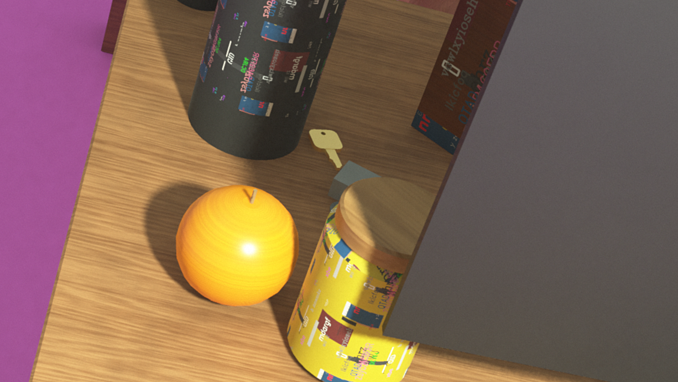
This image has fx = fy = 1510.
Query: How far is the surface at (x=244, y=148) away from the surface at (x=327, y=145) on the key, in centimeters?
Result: 7.4 cm.
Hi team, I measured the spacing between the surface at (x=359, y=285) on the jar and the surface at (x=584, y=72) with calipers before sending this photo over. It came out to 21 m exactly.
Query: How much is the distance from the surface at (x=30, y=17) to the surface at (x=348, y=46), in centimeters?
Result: 149 cm.
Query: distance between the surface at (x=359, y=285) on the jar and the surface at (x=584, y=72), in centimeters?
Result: I think there's been a mix-up: it looks like 21.3 cm, not 21 m.
